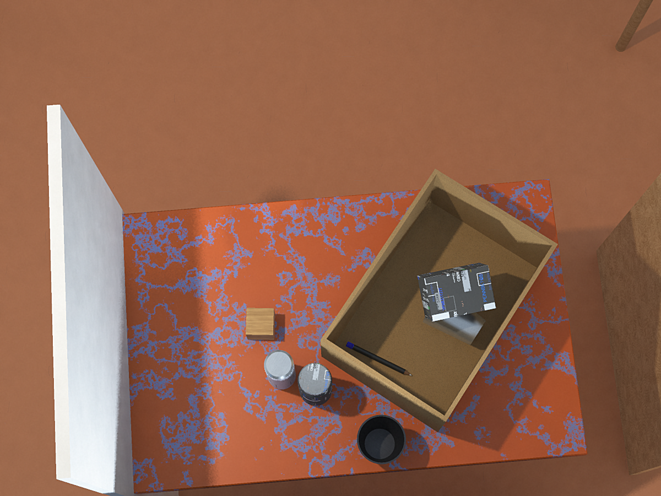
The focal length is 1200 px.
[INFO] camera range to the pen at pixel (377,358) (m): 2.3
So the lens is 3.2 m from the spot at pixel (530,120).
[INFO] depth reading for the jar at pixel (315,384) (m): 2.2
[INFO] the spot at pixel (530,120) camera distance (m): 3.2
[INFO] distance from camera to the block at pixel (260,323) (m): 2.3
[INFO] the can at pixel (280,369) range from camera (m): 2.2
